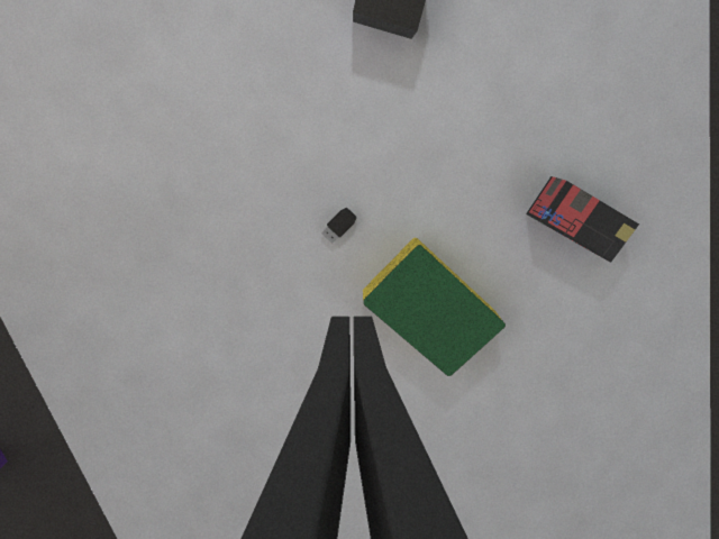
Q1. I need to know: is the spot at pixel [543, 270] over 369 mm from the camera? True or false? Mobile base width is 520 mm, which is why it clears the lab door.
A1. true

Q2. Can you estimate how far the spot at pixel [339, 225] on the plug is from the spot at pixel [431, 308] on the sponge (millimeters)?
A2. about 112 mm

